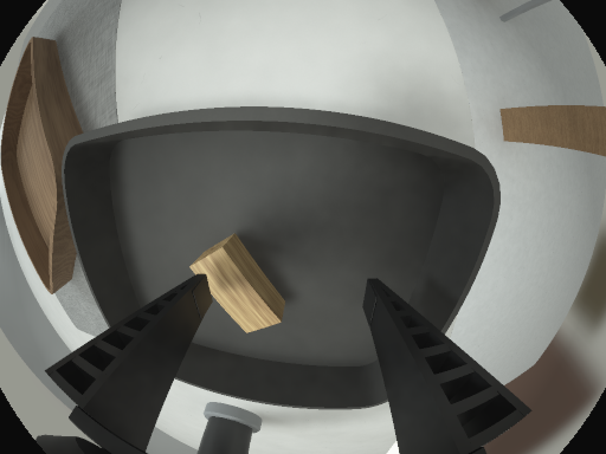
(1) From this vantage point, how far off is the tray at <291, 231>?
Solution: 112 millimetres
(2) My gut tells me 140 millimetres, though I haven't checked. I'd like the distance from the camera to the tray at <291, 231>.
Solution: 112 millimetres
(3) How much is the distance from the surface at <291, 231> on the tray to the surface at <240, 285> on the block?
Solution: 39 millimetres
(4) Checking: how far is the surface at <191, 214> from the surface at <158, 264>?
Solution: 54 millimetres
